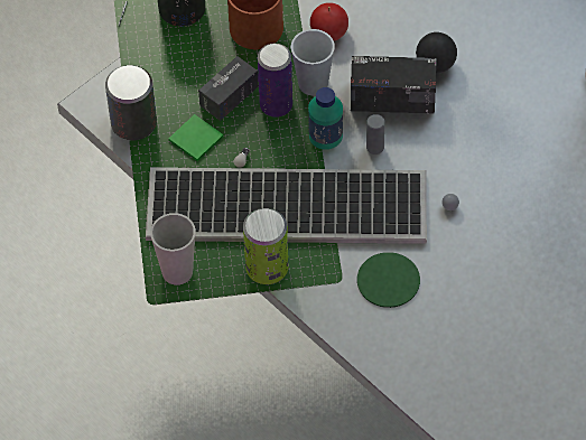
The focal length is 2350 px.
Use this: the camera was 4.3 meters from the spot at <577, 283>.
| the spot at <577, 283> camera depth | 4.3 meters |
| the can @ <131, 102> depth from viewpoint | 4.38 meters |
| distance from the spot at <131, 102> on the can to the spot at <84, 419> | 0.99 meters |
